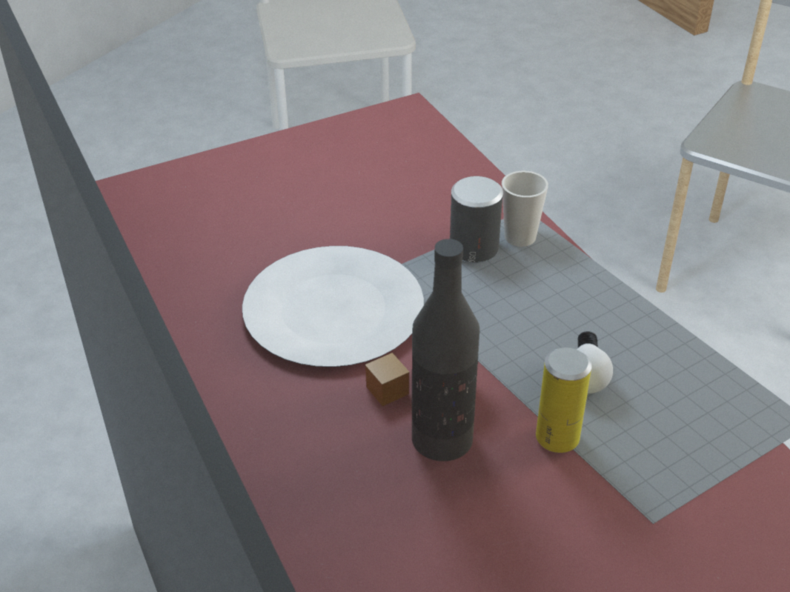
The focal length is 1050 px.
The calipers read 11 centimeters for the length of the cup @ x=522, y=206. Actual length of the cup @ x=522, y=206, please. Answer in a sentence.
The stated value is 11 centimeters.
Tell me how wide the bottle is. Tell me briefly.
7.3 centimeters
